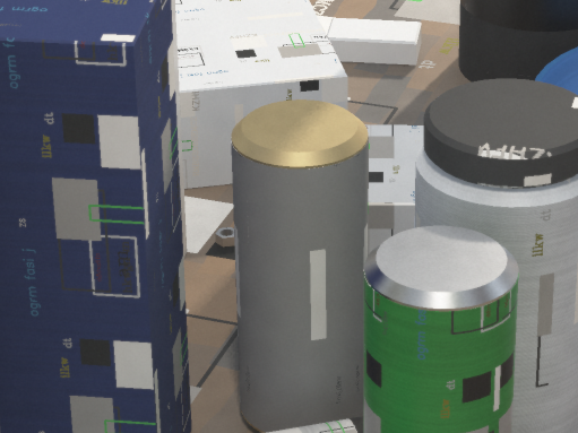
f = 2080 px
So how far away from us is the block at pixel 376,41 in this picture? 1154 mm
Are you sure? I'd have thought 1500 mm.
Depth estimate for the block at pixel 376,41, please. 1154 mm
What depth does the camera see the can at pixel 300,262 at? 801 mm
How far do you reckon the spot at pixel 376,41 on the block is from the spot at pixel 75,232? 443 mm
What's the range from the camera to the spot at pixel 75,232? 742 mm
